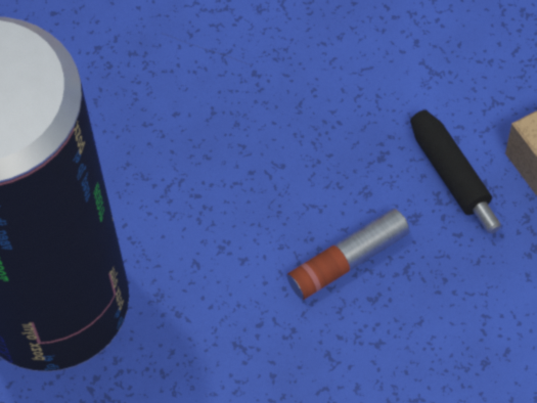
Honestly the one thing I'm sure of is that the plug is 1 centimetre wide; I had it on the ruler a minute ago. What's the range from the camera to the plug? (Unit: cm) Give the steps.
Physical size = 1.0 cm, as given
Edge pixels: (443, 181), (468, 164)
Size in pixels = √((468 - 443)² + (181 - 164)²) = 30 px
Focal length ≈ 1570 px
Distance = focal length × physical size / size in pixels = 1570 × 1.0 / 30 = 52.3 cm
